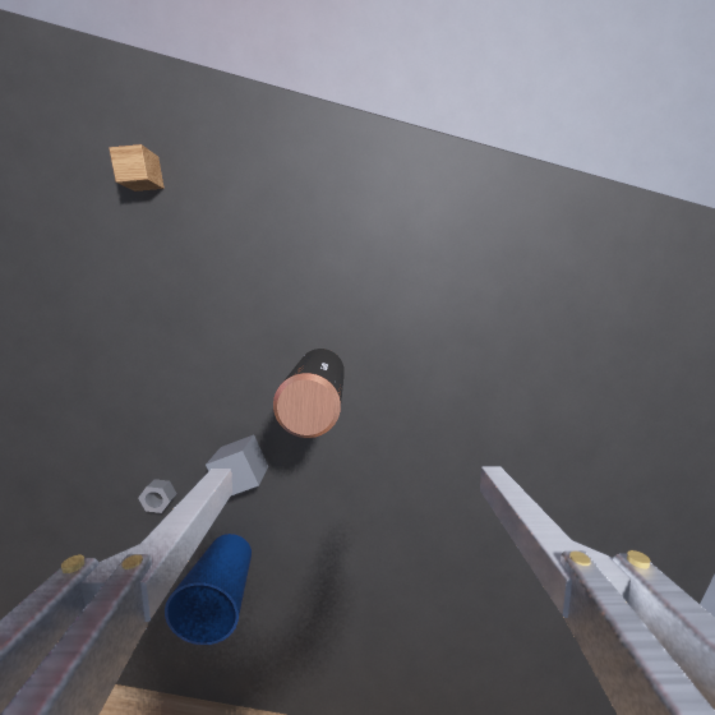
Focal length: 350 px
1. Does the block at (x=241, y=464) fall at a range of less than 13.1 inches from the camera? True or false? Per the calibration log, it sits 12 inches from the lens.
True.
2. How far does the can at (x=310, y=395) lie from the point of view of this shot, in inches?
8.6
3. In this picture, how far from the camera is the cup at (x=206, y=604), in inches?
12.8
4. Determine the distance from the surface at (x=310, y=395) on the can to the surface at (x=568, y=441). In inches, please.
10.9
